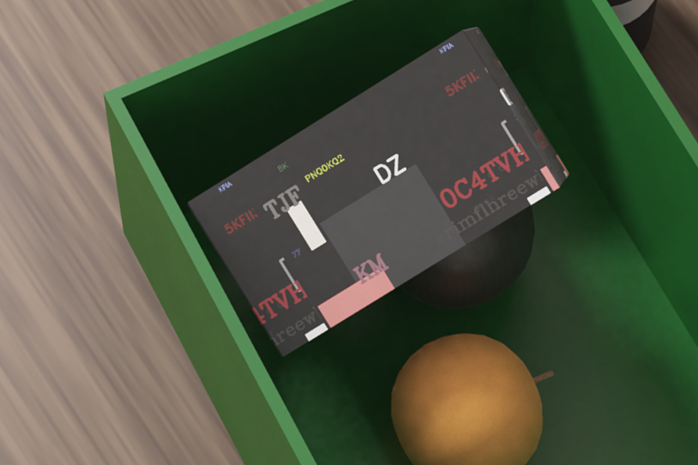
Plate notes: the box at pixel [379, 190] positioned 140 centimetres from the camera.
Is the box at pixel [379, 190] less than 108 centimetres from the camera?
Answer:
No
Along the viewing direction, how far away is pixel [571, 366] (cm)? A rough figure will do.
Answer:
About 153 centimetres
